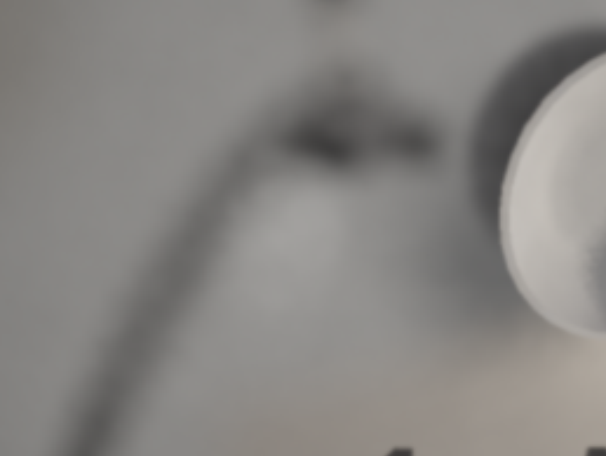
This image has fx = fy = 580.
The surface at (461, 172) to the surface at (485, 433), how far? 12.5 cm
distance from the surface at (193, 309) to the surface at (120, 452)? 9.1 cm
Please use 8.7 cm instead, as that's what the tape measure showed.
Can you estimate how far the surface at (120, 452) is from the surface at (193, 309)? 8.7 cm
